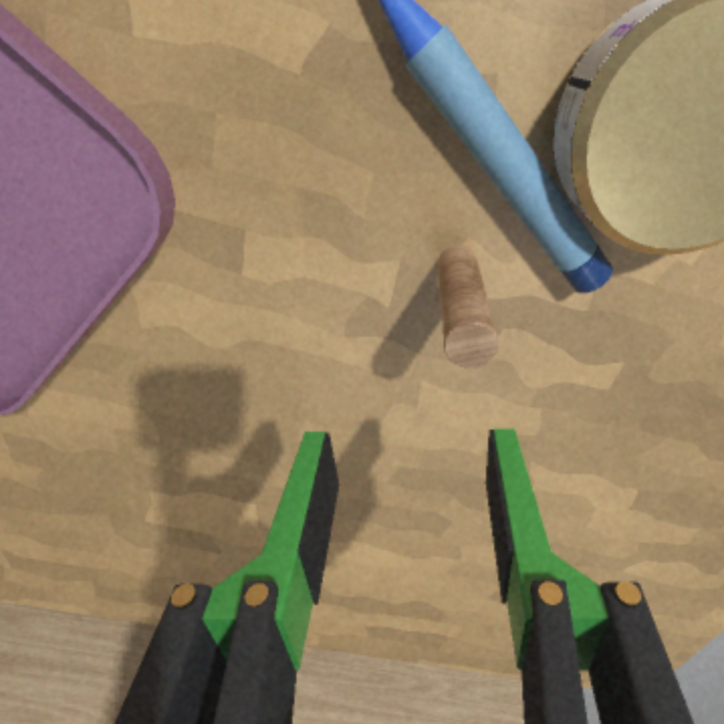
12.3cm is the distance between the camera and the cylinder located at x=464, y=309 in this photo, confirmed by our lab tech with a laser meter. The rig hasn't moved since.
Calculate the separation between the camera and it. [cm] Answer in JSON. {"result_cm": 12.3}
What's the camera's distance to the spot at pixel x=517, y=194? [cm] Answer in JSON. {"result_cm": 13.6}
